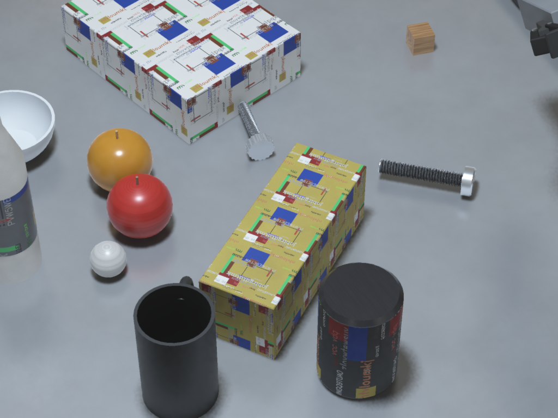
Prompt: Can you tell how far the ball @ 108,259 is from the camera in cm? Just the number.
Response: 138

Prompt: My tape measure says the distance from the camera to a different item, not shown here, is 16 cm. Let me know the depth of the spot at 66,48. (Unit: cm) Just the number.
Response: 164

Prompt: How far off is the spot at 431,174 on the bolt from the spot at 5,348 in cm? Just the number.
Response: 46

